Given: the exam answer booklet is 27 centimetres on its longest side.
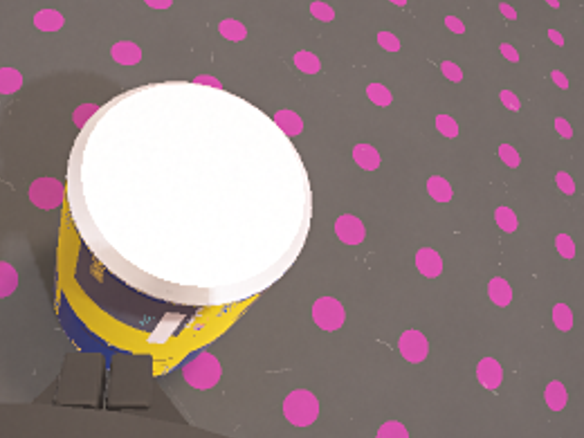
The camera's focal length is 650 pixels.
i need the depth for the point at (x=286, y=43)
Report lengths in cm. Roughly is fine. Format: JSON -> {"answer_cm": 37}
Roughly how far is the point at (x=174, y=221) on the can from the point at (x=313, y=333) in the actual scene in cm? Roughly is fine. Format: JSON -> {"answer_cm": 14}
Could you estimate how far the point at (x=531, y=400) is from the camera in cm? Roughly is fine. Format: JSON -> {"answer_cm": 33}
